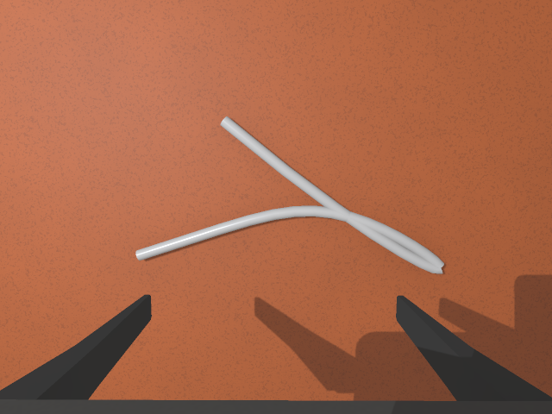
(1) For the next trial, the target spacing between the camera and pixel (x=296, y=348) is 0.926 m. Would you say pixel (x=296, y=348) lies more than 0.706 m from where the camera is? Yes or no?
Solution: No.
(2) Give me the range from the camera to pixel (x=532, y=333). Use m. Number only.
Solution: 0.224
